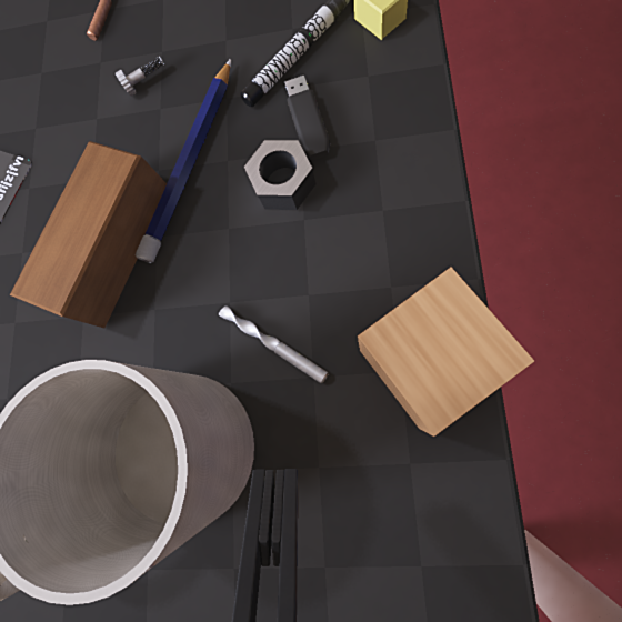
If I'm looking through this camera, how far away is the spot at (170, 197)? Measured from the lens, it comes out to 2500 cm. It looks closer to 23.1 cm, so I'd double-check that 2500 cm.
